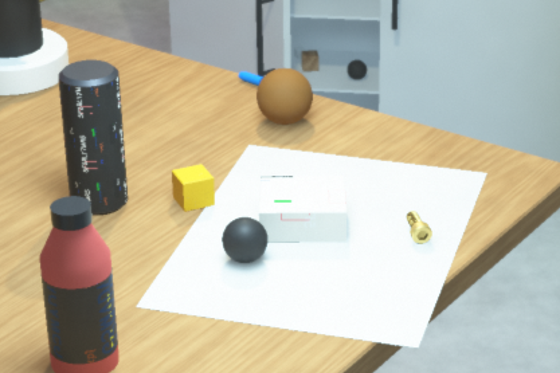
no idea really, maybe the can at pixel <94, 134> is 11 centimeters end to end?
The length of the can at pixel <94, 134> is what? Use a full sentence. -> The longest visible dimension of the can at pixel <94, 134> is 14 centimeters.
